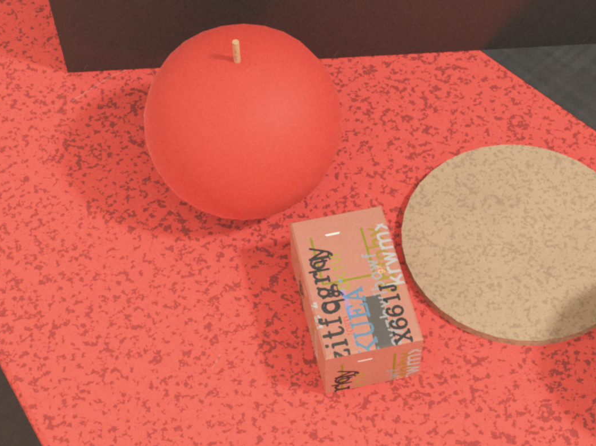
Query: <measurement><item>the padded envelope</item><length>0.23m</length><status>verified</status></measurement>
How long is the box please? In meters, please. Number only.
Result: 0.066
